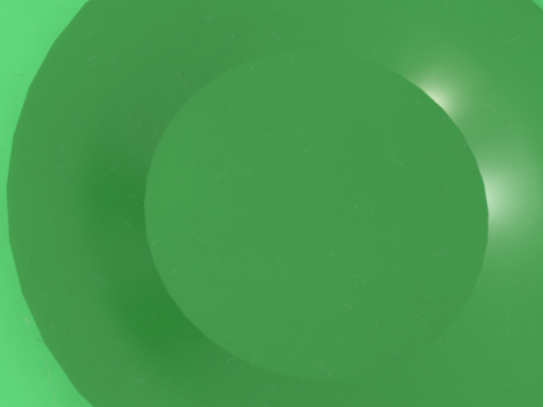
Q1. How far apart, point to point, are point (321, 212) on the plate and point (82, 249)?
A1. I'd say 6.7 cm.

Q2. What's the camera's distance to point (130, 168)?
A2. Point (130, 168) sits about 45.3 cm away.

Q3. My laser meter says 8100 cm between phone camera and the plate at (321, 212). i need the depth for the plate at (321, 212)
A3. Roughly 45.7 cm. The 8100 cm figure must have the wrong number or unit.

